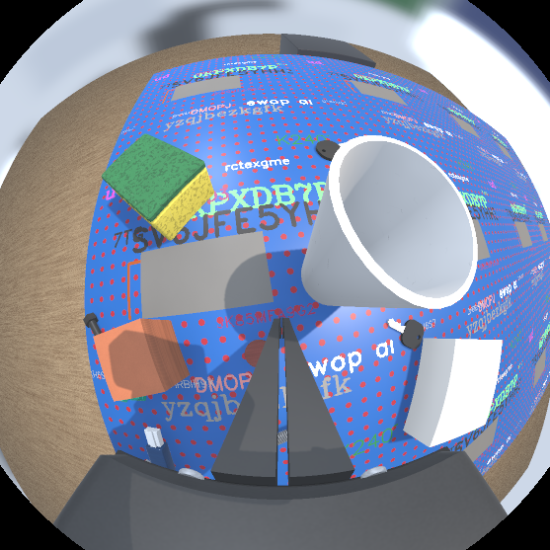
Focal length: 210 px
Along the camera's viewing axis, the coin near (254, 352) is 13.6 cm out.
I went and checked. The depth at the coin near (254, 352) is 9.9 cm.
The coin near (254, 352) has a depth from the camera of 9.9 cm.
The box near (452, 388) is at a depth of 7.1 cm.
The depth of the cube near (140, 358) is 6.7 cm.
